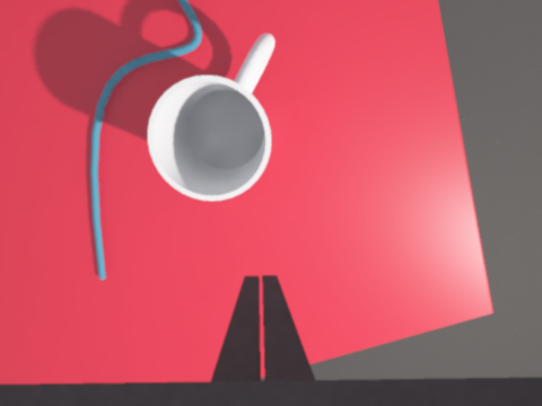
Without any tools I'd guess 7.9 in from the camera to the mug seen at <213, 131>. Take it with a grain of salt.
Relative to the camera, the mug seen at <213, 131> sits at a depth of 10.3 in.
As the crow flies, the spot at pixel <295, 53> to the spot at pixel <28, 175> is 10.1 in.
